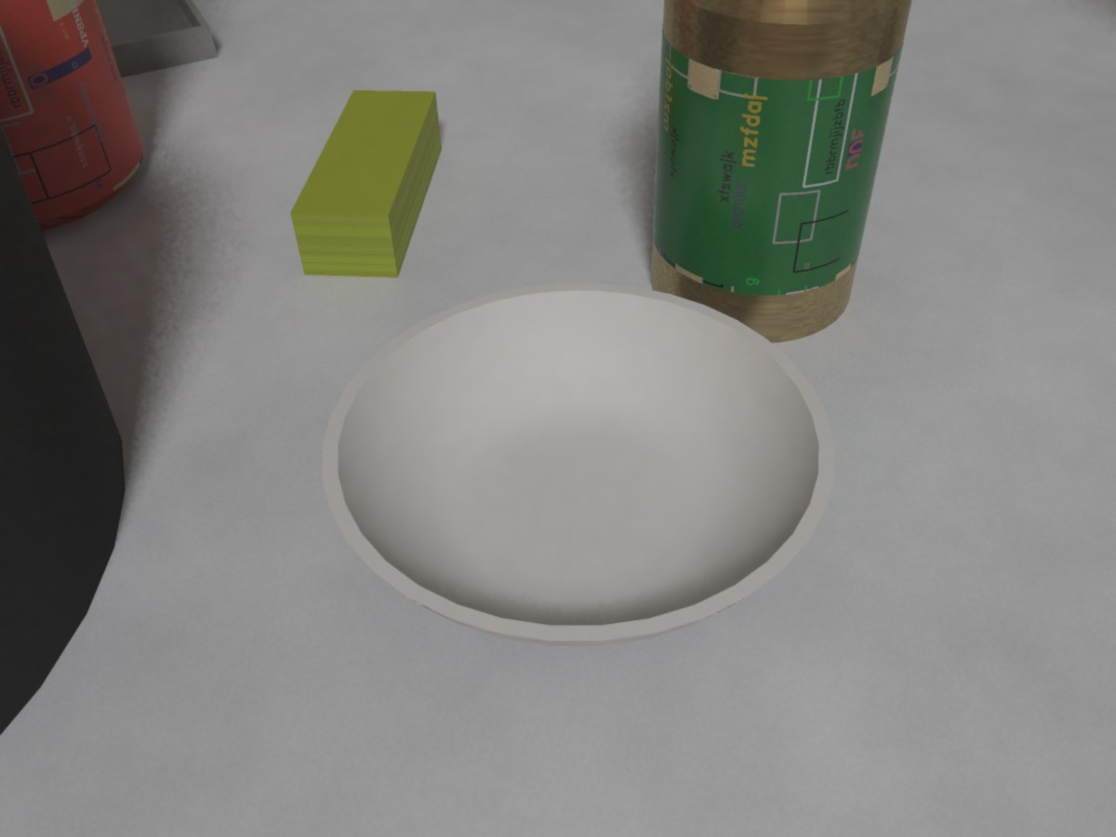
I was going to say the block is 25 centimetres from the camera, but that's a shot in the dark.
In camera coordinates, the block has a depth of 28.4 centimetres.
